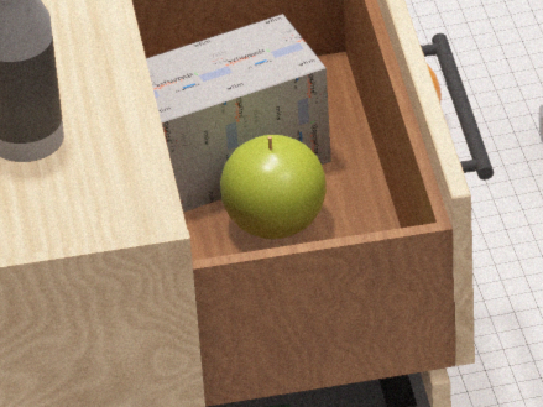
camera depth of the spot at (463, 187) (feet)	7
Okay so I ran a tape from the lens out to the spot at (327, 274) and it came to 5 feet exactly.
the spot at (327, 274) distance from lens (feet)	5
